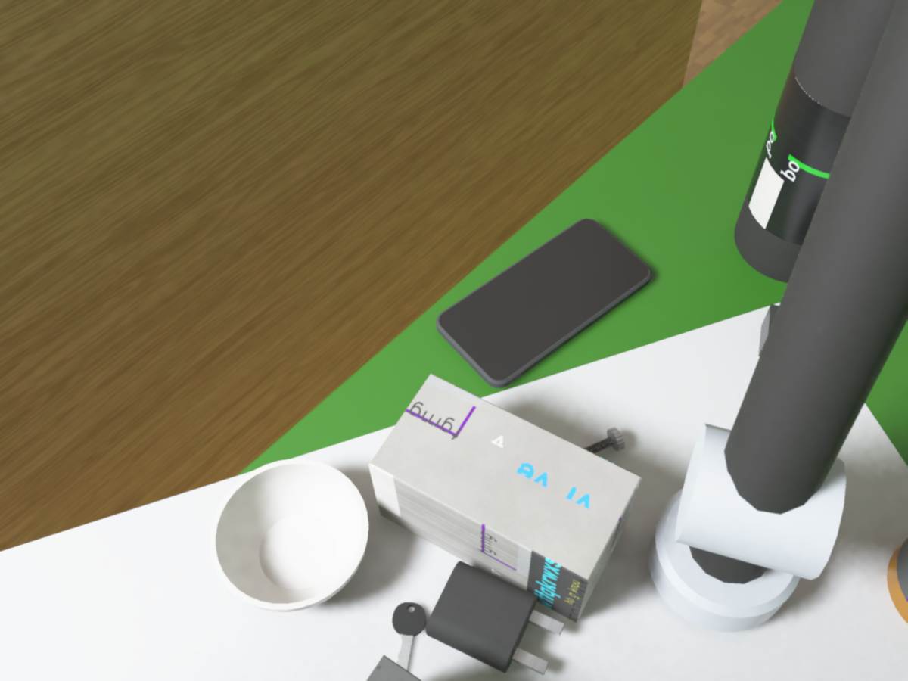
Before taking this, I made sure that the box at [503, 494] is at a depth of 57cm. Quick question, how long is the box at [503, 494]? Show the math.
Depth = 57.0 cm (as stated)
Endpoints: (387, 437), (611, 551)
Size in pixels = √((611 − 387)² + (551 − 437)²) = 251 px
Focal length ≈ 940 px
True size = depth × size in pixels ÷ focal length = 57.0 × 251 ÷ 940 = 15.2 cm
